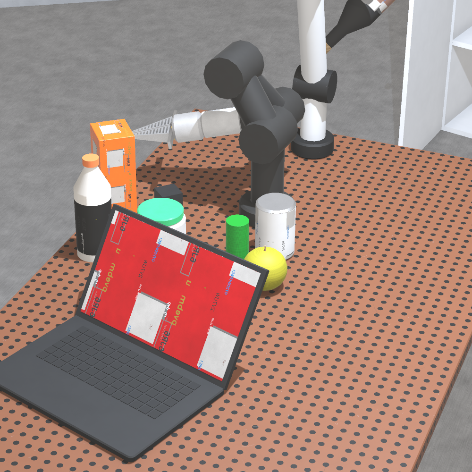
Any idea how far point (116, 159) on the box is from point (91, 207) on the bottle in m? 0.13
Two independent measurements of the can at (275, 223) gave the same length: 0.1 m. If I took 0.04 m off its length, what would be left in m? 0.06
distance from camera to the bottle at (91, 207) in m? 2.44
